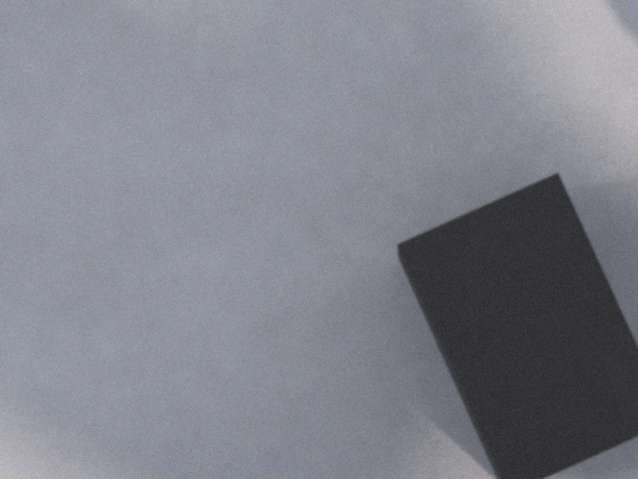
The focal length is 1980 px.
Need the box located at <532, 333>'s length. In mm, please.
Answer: 62 millimeters
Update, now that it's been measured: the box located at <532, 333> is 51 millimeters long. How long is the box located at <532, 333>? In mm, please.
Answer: 51 millimeters
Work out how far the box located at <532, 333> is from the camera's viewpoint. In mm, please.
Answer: 373 millimeters
